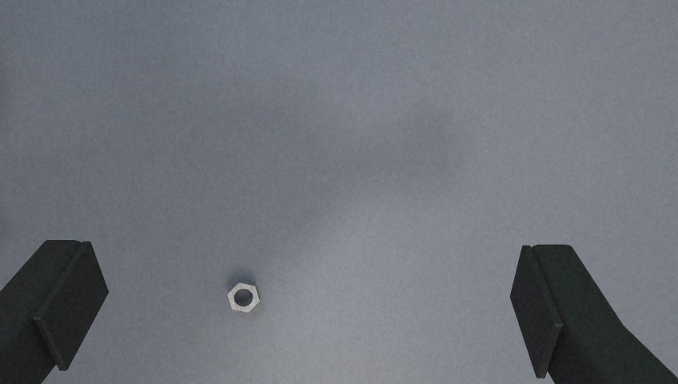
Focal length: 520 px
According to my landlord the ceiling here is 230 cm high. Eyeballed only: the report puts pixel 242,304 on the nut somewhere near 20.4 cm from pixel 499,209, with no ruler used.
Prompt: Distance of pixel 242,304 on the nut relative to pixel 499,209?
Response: Estimated: 9.8 cm.

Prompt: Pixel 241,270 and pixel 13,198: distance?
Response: About 7.6 cm apart.

